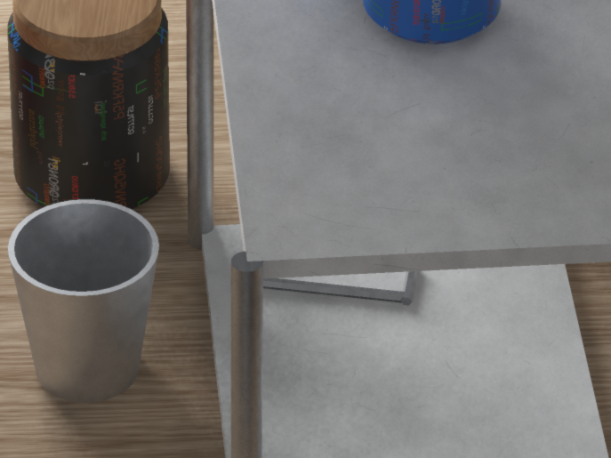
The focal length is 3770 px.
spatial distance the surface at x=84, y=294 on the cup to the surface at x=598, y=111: 0.9 ft
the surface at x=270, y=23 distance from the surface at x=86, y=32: 0.7 ft
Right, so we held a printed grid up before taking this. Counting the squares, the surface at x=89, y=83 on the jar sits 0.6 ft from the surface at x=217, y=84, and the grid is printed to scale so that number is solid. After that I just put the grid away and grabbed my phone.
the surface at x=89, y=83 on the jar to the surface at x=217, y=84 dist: 0.6 ft
